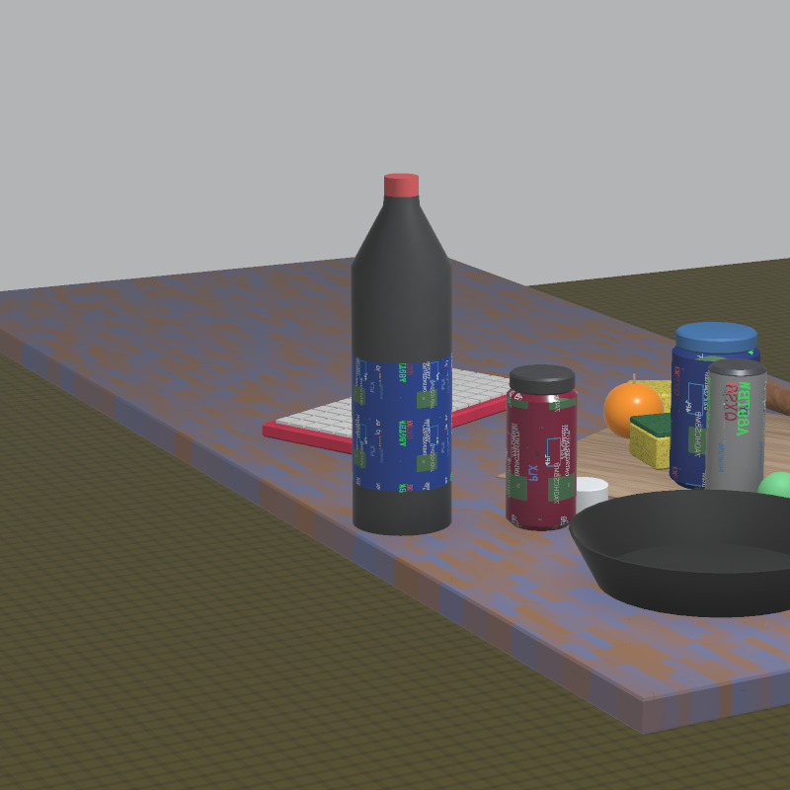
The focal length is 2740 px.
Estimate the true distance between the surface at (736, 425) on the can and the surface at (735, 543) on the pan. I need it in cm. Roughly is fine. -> 13cm
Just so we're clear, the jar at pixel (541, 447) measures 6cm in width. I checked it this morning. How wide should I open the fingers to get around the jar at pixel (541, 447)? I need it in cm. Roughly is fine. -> 6cm
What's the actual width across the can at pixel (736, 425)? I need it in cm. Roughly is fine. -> 5cm
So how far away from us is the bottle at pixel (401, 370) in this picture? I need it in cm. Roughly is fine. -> 230cm
